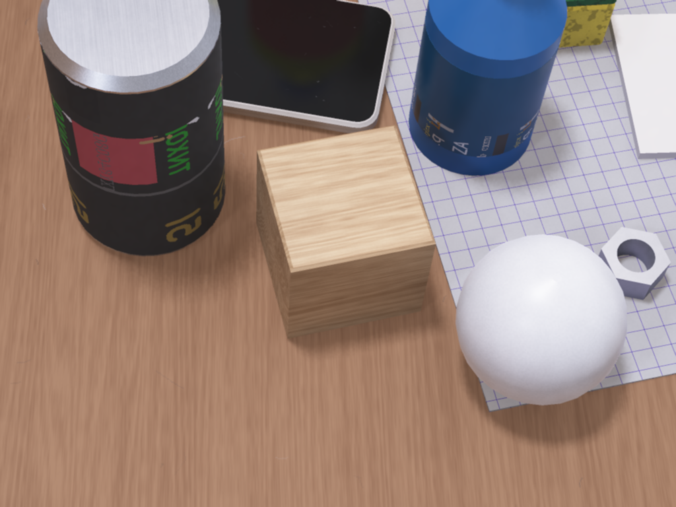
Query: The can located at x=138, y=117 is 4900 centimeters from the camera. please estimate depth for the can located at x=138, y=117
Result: That 4900 centimeters doesn't fit this picture. I'd estimate 49.9 centimeters.
